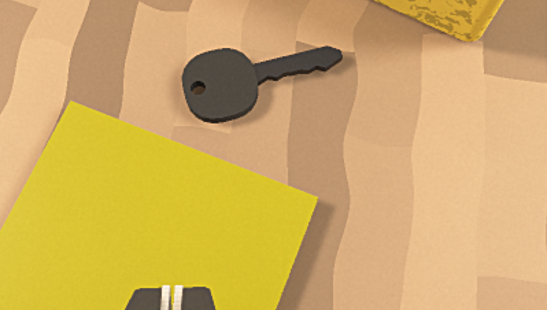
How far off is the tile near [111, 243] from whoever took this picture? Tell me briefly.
Somewhere near 15.2 cm.
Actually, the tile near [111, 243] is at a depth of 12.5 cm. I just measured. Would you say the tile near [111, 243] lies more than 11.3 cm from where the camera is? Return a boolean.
True
